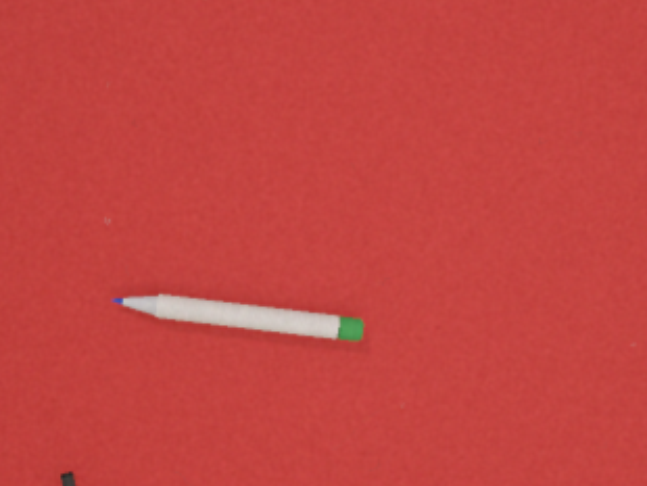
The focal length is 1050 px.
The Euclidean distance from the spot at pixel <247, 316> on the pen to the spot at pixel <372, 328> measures 0.05 meters.
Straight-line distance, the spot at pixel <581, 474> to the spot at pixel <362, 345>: 0.105 meters.
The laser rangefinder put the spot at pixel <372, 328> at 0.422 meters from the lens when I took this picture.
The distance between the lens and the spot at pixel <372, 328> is 0.422 meters.
